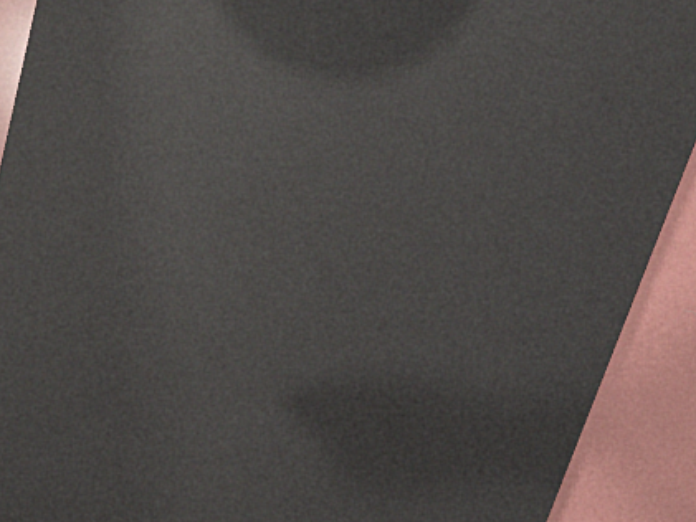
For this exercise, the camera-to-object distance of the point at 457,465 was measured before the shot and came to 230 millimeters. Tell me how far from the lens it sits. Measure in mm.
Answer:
230 millimeters
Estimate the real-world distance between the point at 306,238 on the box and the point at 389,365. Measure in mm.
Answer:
45 millimeters
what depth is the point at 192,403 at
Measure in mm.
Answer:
224 millimeters
